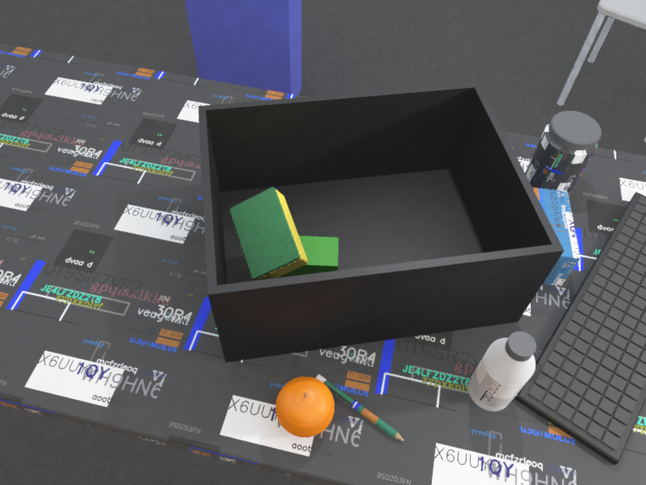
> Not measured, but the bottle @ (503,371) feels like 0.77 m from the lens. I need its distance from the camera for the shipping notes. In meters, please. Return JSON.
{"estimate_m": 0.626}
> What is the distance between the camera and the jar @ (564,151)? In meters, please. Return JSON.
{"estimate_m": 0.809}
